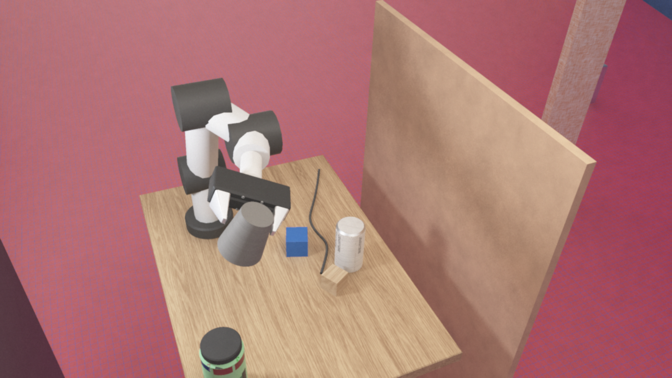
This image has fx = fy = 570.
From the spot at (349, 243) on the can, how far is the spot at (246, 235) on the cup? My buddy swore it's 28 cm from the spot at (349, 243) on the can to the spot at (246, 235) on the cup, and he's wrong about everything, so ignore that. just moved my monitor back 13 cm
~39.1 cm
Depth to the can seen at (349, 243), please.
~125 cm
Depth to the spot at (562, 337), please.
~209 cm
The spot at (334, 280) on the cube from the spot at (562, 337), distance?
~124.6 cm
